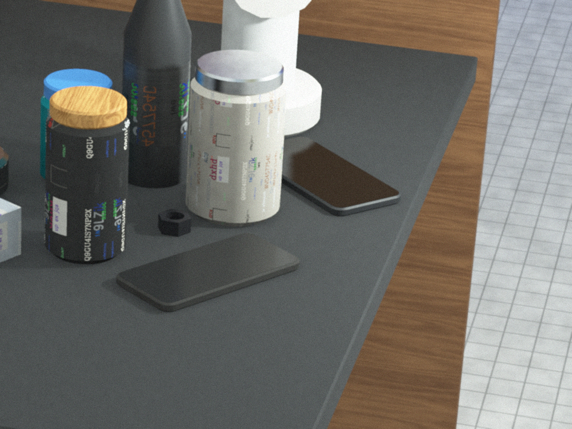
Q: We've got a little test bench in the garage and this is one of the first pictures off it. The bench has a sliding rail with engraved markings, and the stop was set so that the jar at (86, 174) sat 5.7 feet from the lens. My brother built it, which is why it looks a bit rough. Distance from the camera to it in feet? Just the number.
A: 5.7
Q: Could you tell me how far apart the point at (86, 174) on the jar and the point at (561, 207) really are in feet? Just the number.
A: 5.9
